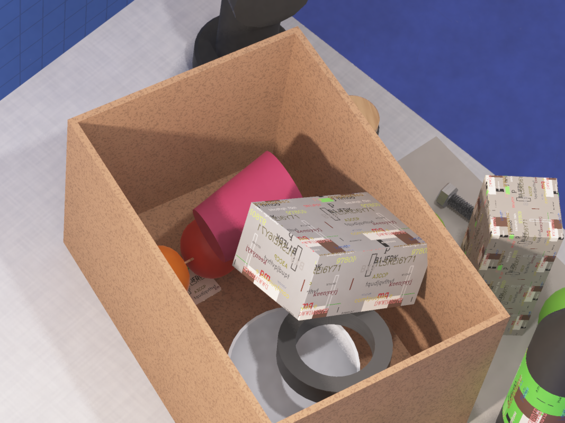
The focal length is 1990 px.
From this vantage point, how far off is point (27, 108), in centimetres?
218cm
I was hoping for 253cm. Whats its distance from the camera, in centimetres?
218cm
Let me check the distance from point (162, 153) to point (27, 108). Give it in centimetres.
22cm
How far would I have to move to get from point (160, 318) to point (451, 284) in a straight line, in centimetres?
28cm
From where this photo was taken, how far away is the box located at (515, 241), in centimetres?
193cm
